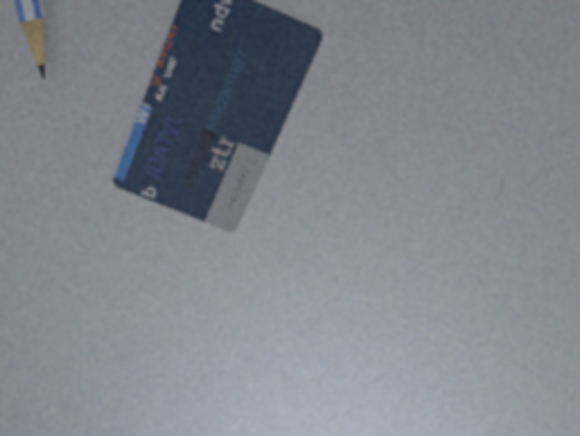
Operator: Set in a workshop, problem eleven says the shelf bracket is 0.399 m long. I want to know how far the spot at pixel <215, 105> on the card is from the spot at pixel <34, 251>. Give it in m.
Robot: Approximately 0.096 m
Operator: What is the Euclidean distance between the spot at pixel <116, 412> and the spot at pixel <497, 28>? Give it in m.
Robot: Approximately 0.224 m
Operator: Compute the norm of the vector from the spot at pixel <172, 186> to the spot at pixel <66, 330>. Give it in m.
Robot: Approximately 0.08 m
